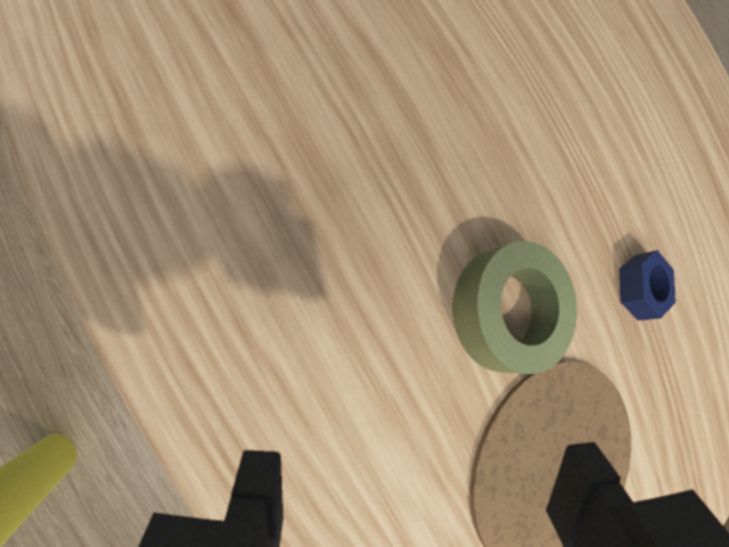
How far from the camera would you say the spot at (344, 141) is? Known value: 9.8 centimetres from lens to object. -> 9.8 centimetres.
